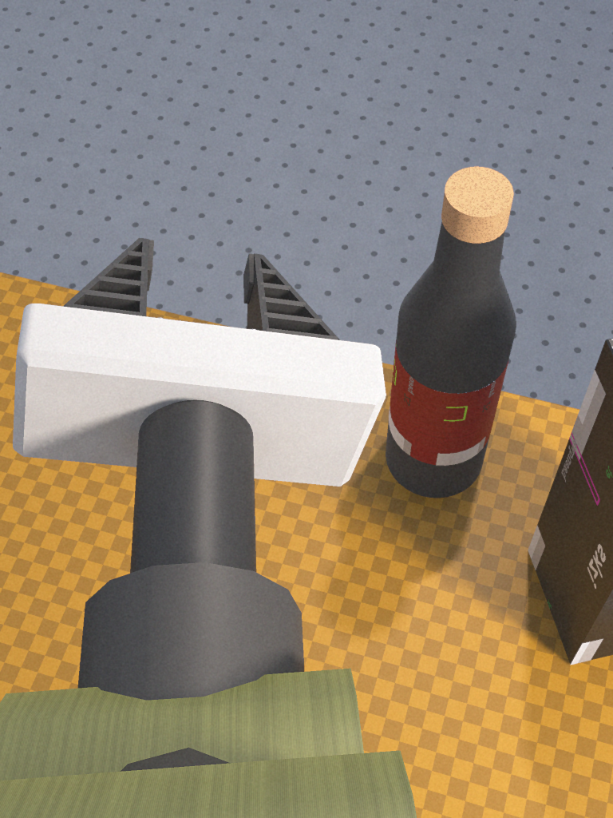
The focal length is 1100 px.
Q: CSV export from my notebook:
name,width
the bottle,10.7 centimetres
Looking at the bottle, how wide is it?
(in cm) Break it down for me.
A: Real size = 10.7 cm (given)
No estimate is needed, so the answer is 10.7 cm.
